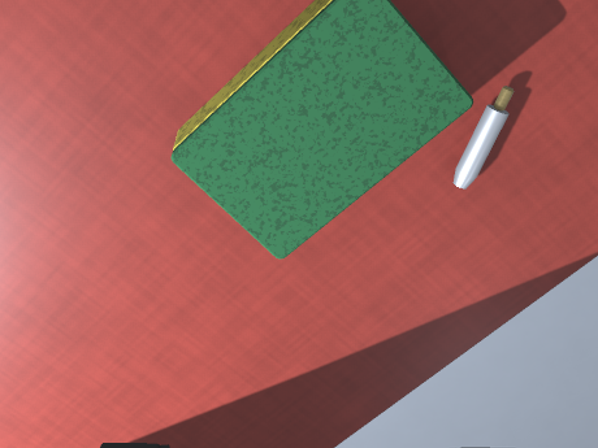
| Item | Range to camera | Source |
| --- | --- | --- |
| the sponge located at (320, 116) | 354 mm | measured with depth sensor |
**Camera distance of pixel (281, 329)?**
That's 454 mm.

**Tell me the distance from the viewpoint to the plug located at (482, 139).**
392 mm from the camera.

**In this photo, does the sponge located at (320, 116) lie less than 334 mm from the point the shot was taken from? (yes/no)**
No

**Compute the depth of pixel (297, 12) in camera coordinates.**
That's 368 mm.

